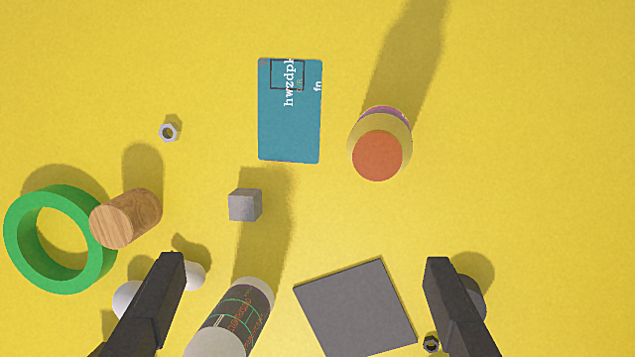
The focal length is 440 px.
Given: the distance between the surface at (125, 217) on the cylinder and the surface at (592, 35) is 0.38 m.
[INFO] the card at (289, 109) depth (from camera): 0.36 m.
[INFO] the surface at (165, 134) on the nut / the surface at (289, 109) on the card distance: 0.11 m.
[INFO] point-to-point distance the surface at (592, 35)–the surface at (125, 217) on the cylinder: 0.38 m.
